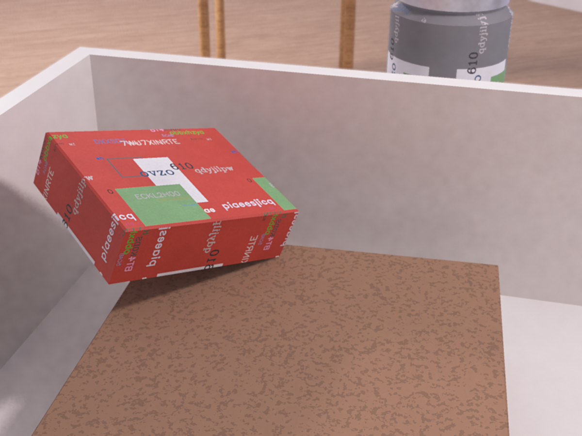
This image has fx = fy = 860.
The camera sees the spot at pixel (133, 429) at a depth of 30 centimetres.
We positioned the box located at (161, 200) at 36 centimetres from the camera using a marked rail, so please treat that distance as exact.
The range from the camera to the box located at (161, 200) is 36 centimetres.
